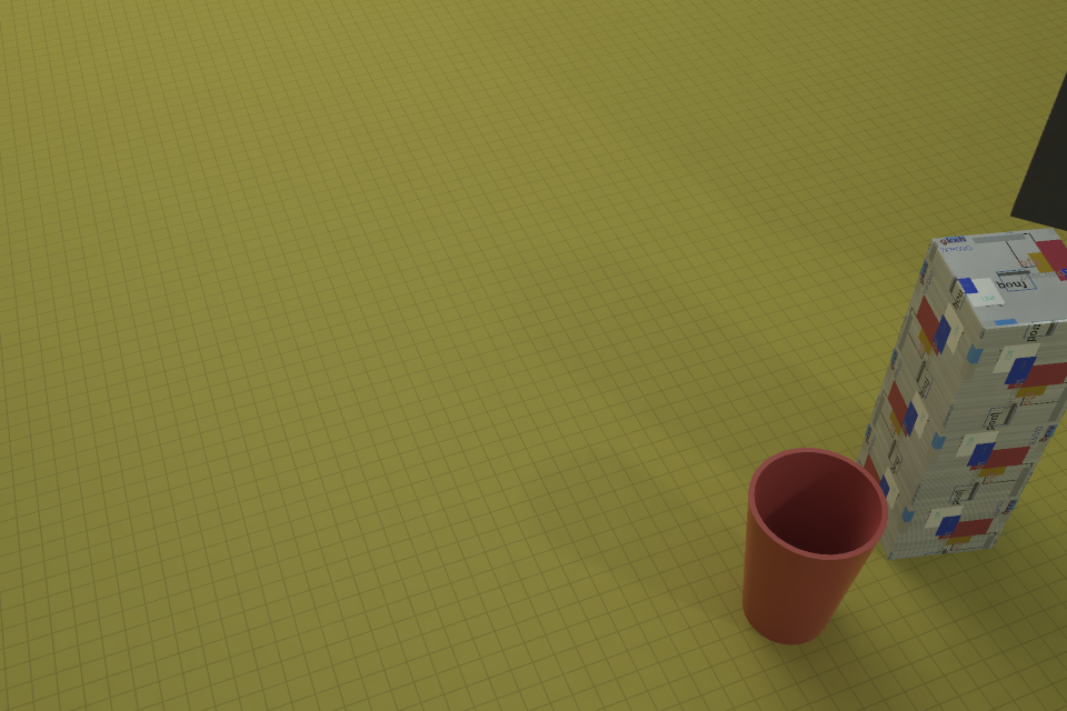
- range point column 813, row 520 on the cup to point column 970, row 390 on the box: 4.6 in
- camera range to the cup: 24.2 in
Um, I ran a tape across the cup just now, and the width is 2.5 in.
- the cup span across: 2.5 in
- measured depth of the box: 21.8 in
